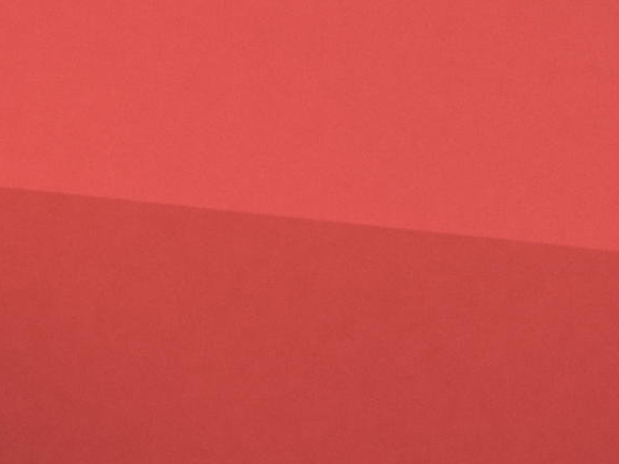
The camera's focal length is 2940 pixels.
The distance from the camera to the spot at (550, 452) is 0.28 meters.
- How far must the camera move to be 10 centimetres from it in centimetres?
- 18 centimetres.
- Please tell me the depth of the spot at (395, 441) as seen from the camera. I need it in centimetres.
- Approximately 28.1 centimetres.
